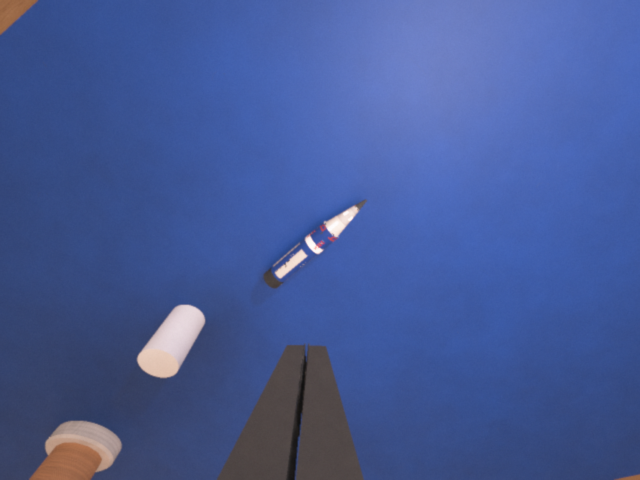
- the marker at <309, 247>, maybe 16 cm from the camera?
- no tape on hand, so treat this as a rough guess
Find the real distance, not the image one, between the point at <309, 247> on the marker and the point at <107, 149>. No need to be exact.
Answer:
About 18 cm.
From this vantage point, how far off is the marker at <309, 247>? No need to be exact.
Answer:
About 24 cm.
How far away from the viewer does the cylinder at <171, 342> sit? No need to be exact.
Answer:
About 25 cm.
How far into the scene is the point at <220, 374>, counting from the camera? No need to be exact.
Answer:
About 33 cm.
